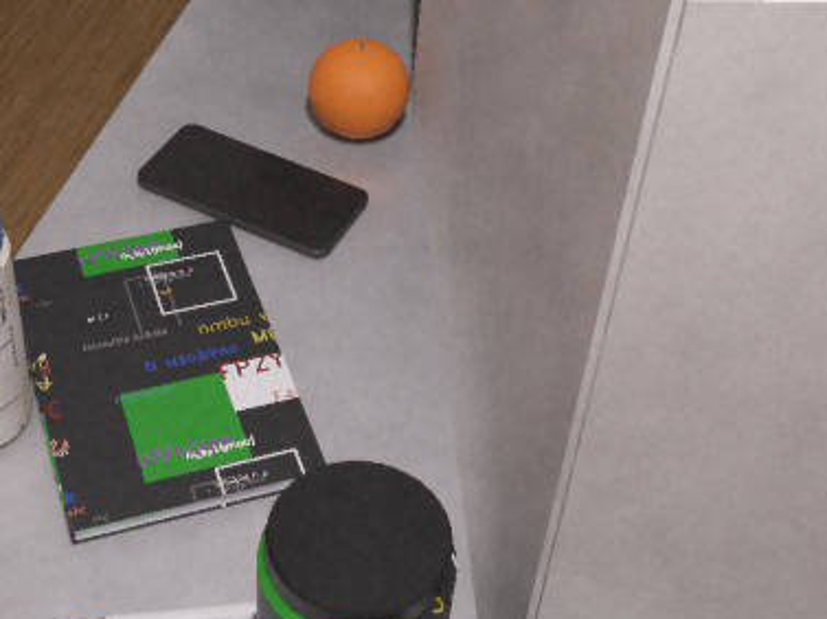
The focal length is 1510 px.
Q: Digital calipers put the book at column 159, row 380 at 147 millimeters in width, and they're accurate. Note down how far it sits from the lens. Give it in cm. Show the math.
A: Real span = 14.7 cm (from the question)
Endpoints: (37, 404), (278, 344)
Span in the image = sqrt((278 - 37)**2 + (404 - 344)**2) = 248 px
Depth = focal length * real span / span in the image = 1510 * 14.7 / 248 = 89.5 cm
